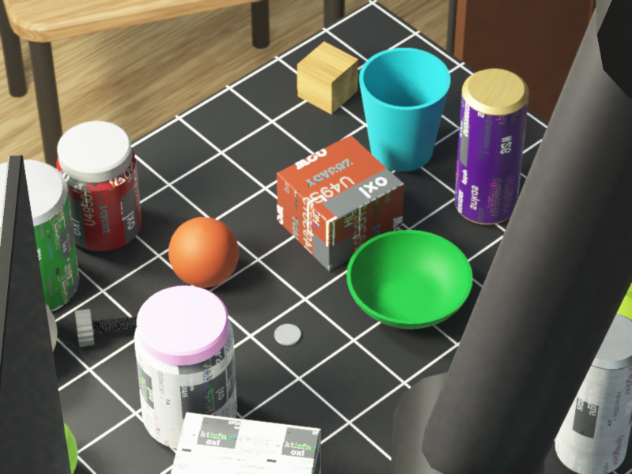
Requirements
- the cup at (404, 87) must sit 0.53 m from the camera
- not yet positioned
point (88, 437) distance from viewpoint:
1.53 m
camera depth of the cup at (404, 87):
1.72 m
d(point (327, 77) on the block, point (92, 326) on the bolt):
0.33 m
